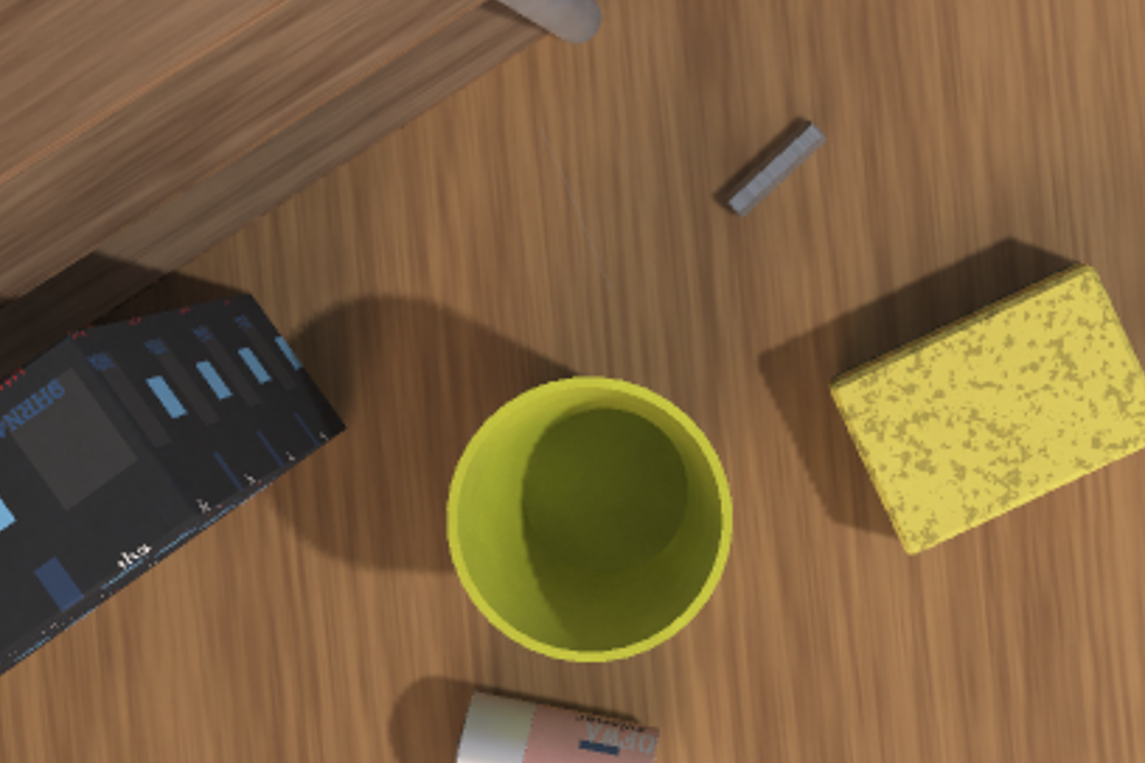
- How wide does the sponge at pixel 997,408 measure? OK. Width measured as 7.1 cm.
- 7.1 cm.
